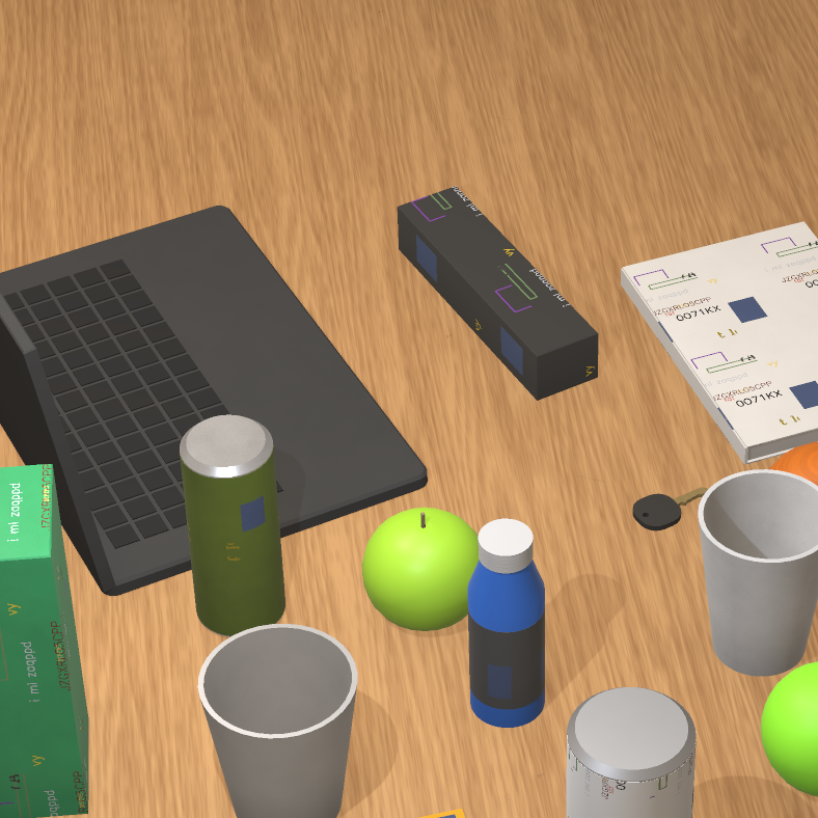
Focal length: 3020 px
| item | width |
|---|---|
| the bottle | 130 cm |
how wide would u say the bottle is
It looks closer to 4 cm, so I'd double-check that 130 cm.
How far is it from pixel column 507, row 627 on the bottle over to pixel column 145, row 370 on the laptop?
39 cm.
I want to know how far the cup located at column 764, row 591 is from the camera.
168 cm.
